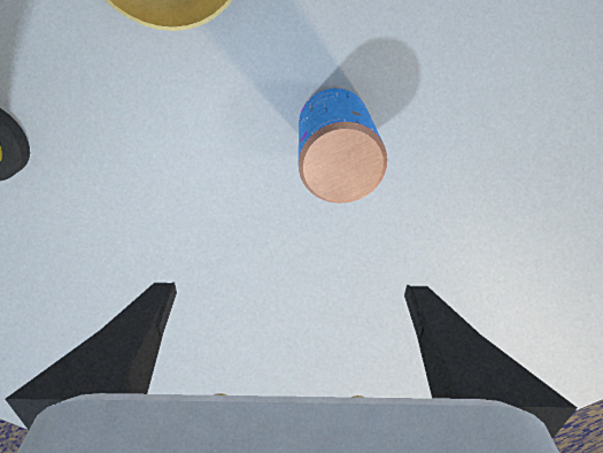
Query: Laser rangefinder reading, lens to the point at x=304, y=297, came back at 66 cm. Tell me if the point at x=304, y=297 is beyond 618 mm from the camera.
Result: Yes
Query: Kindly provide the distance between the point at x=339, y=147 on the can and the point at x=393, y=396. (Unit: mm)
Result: 636 mm
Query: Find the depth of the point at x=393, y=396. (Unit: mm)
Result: 817 mm
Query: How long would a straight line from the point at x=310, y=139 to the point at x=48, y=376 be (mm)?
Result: 288 mm
